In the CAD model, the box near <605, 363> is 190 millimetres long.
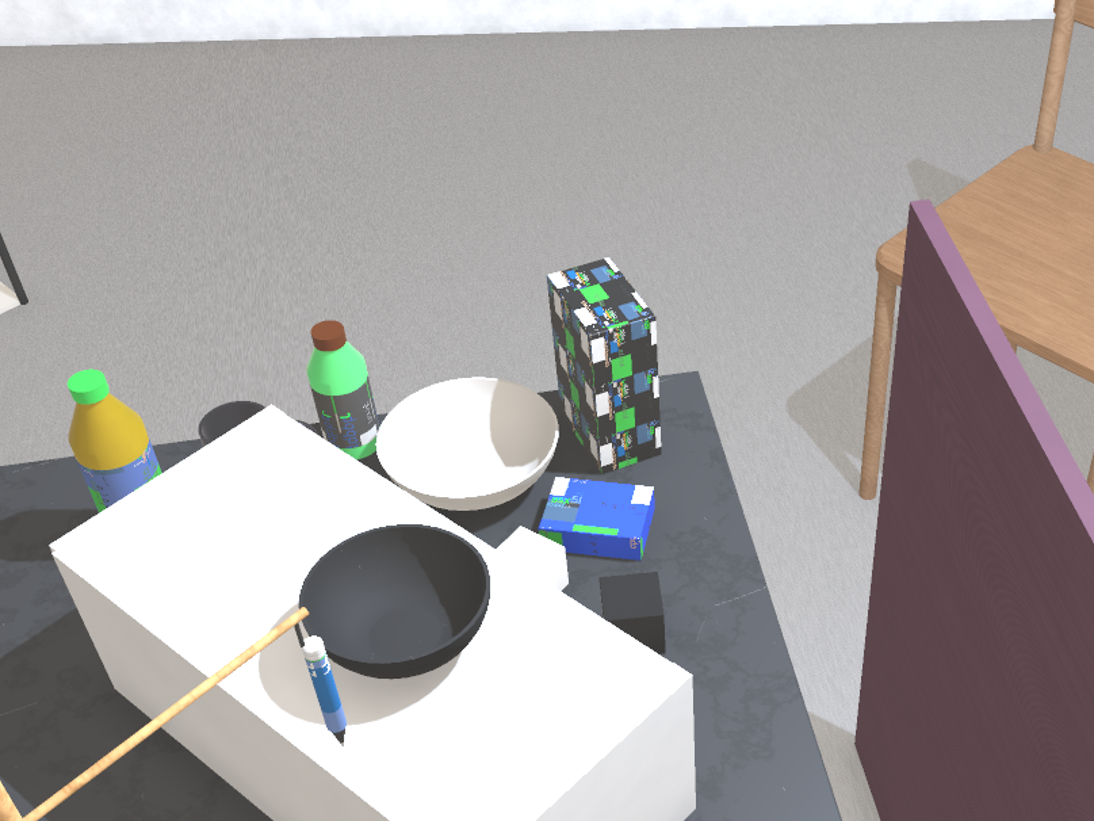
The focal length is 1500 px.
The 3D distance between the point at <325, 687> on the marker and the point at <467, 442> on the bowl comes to 608 millimetres.
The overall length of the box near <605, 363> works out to 190 millimetres.
